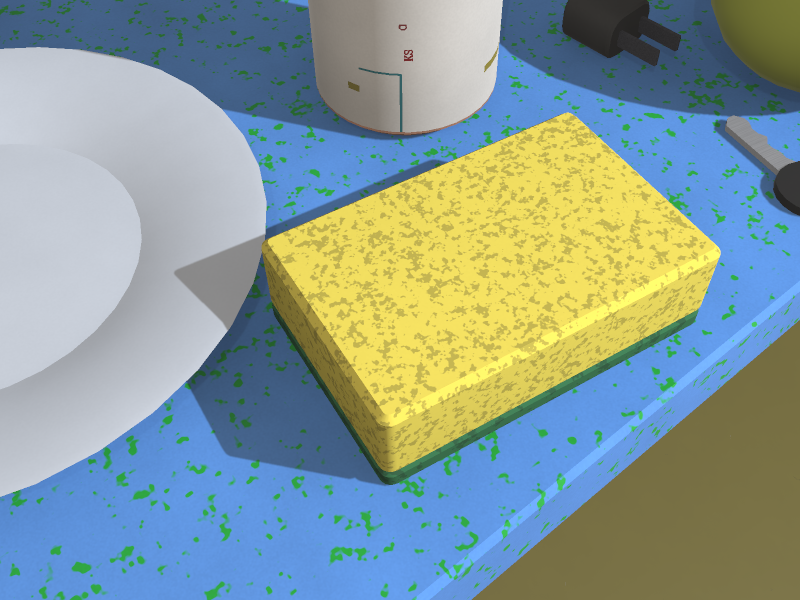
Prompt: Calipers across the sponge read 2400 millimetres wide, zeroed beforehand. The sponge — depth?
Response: About 241 millimetres

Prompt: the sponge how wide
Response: 2400 millimetres can't be right. It looks like about 74 millimetres.

